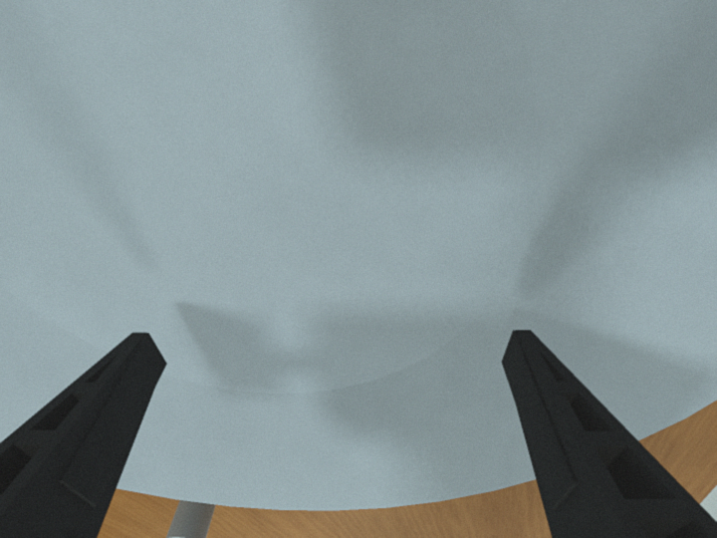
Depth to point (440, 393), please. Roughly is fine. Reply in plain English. The camera sees point (440, 393) at a depth of 12 cm.
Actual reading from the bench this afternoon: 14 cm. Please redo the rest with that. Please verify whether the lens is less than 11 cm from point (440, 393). no
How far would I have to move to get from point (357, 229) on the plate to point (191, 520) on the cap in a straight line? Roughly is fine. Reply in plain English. A string stretched from point (357, 229) on the plate to point (191, 520) on the cap would measure 19 cm.
